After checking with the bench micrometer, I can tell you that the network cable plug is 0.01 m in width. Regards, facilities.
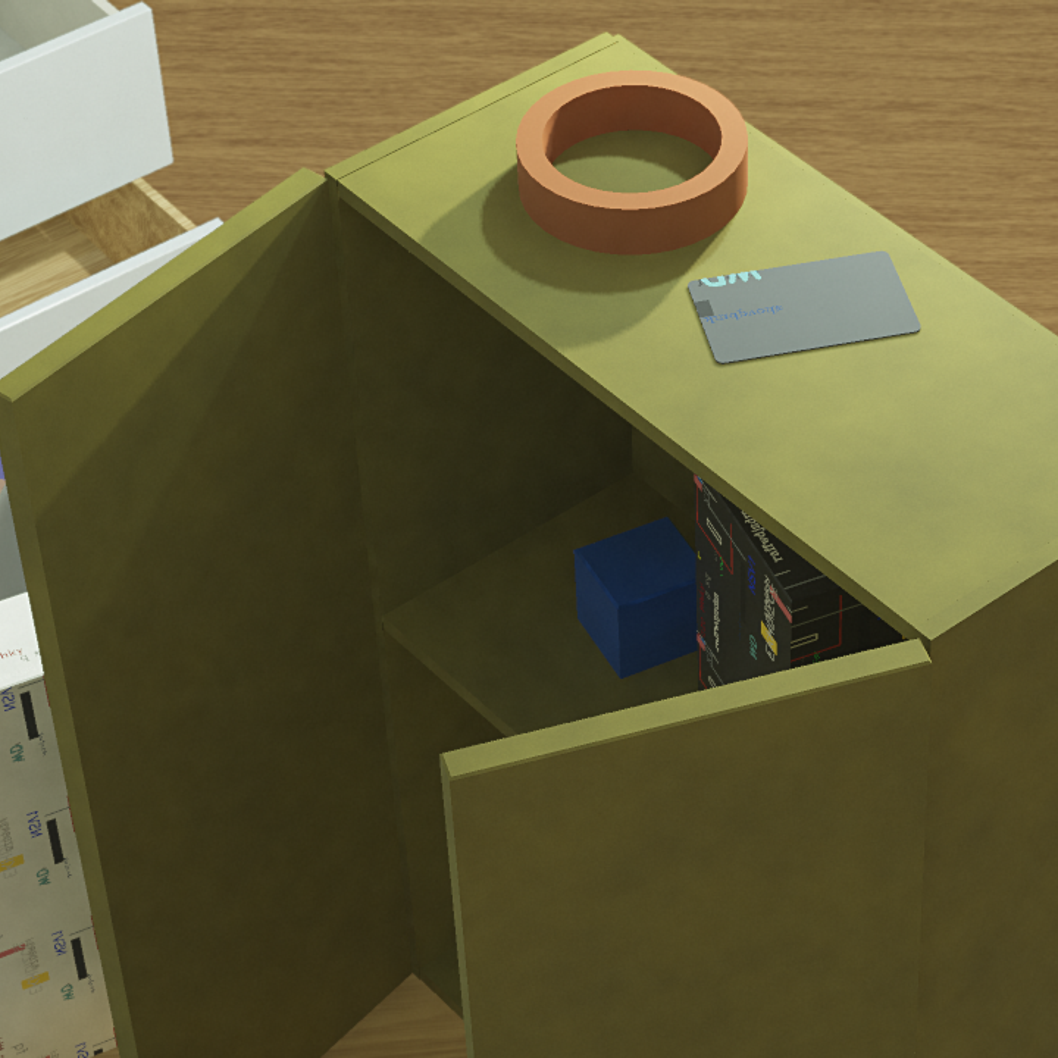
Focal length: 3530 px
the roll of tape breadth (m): 0.1
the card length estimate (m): 0.08
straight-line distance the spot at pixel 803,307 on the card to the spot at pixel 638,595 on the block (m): 0.23
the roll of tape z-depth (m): 1.45
